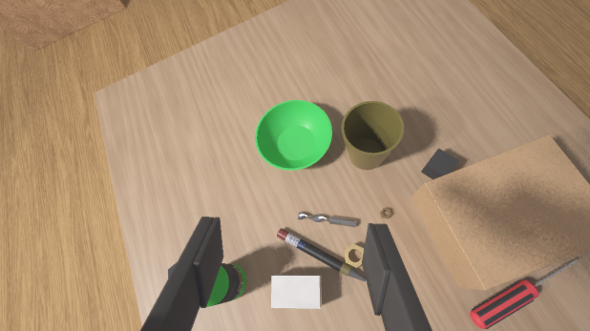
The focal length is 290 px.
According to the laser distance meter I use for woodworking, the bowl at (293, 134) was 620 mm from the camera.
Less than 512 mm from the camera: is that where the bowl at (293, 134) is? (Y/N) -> N
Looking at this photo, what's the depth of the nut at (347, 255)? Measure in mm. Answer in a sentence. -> The depth is 509 mm.
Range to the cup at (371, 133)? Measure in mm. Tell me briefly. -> Depth: 572 mm.
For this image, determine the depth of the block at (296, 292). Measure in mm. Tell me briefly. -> Depth: 473 mm.
